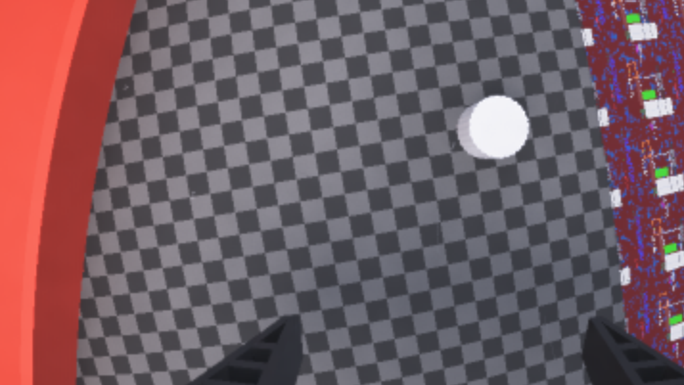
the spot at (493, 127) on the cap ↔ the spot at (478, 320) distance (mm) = 77
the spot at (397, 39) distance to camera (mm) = 193
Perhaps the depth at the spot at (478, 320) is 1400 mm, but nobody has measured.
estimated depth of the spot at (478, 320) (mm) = 198
